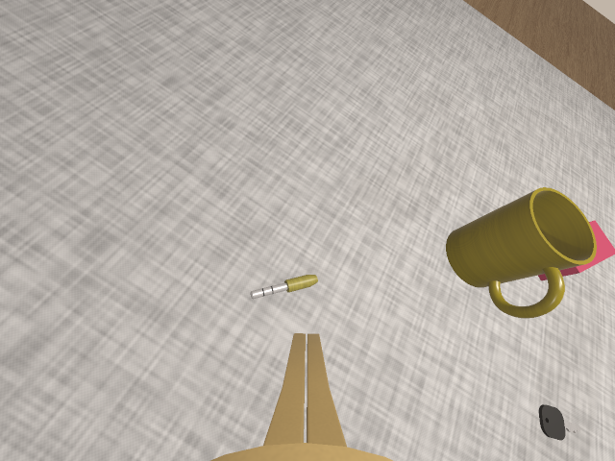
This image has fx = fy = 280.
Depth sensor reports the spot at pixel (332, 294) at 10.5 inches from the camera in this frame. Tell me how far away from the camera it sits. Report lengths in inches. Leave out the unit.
10.5
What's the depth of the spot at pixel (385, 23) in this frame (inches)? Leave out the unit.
18.8
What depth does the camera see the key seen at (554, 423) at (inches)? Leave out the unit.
11.1
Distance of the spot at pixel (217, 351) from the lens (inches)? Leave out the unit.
8.7
